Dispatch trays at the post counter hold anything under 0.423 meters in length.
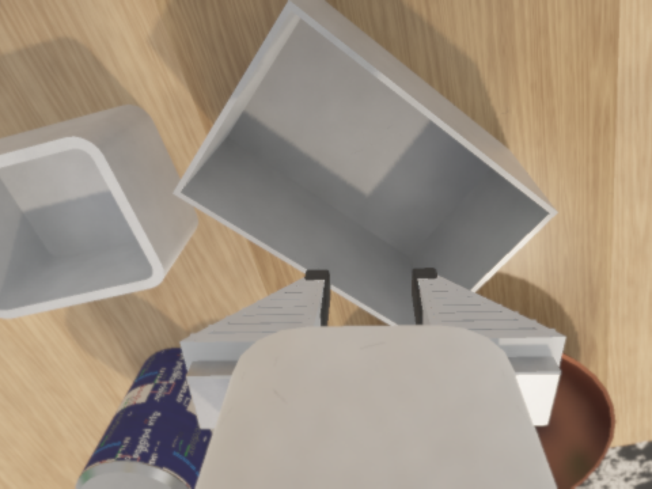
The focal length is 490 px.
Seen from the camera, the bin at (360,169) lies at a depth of 0.307 meters.
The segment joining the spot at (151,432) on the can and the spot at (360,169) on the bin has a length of 0.213 meters.
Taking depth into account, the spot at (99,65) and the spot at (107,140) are 0.064 meters apart.
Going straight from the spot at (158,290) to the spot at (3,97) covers 0.153 meters.
